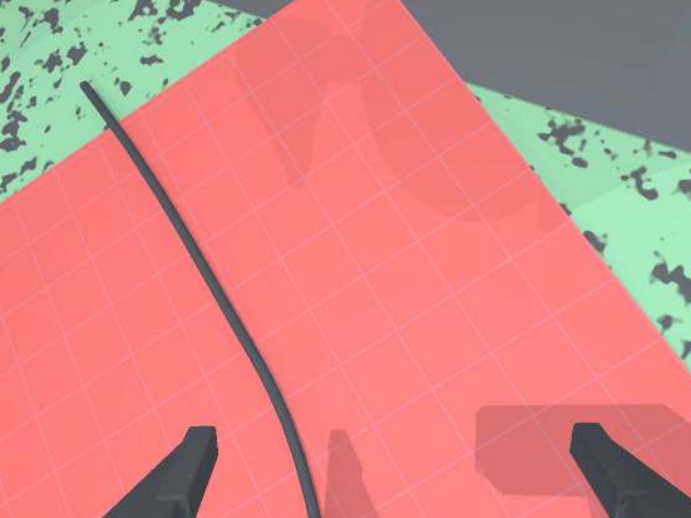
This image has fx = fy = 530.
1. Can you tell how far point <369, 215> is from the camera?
About 225 millimeters.
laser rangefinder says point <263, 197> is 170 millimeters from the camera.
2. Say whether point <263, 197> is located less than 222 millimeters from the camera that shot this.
Yes.
